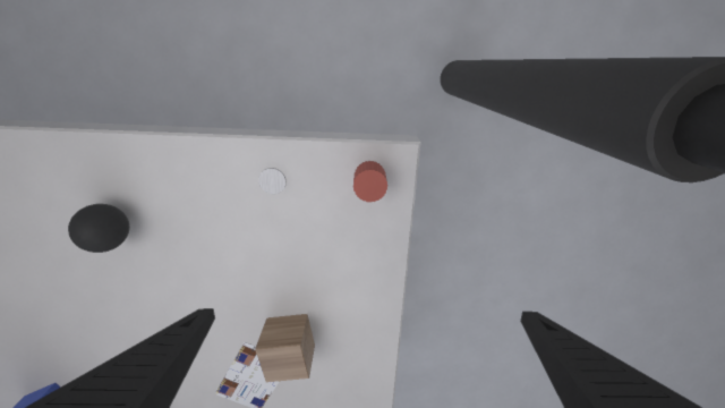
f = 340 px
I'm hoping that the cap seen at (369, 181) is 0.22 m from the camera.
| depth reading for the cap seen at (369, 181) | 0.257 m |
